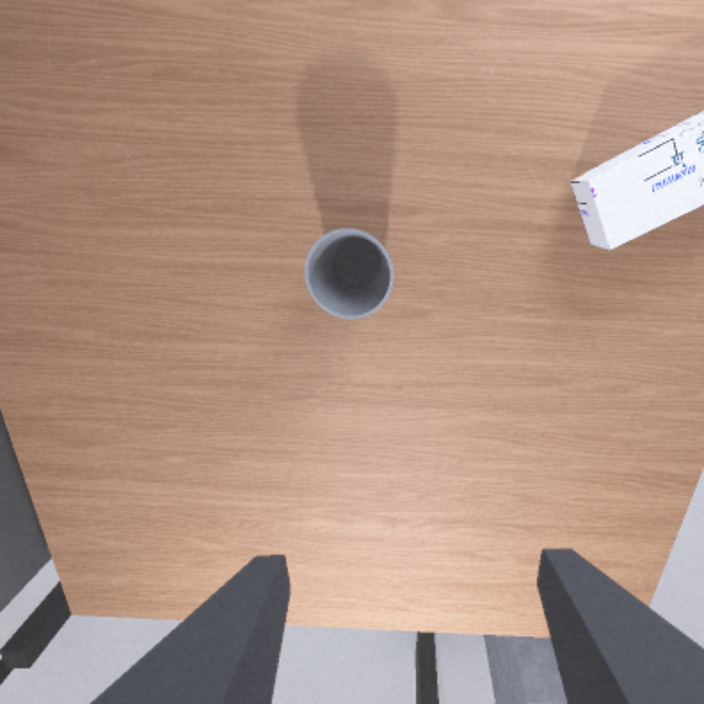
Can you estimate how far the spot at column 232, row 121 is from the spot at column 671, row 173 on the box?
37cm.

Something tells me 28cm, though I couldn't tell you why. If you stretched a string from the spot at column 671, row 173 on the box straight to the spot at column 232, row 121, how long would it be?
37cm.

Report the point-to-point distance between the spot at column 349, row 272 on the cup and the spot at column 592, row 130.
25cm.

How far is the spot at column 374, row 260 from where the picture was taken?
45cm.

